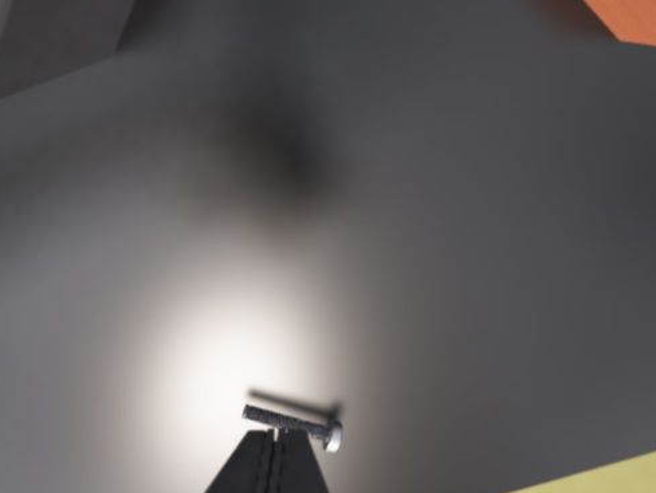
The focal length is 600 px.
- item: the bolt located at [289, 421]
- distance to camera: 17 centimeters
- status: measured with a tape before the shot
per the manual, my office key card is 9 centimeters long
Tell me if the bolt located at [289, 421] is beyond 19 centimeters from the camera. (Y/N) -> N
